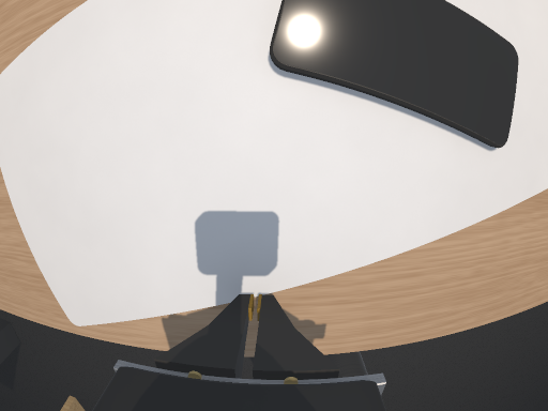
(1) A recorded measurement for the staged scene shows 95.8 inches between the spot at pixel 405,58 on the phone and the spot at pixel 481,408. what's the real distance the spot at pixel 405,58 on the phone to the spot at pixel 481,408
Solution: 95.8 inches
